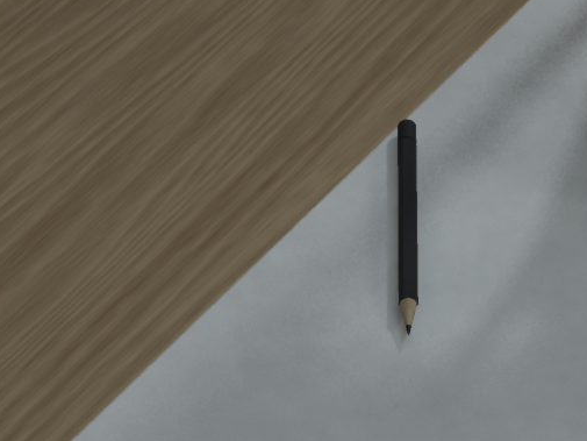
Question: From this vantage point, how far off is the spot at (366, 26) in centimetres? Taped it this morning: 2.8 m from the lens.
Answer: 280 cm

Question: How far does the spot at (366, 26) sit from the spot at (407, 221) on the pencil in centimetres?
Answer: 140 cm

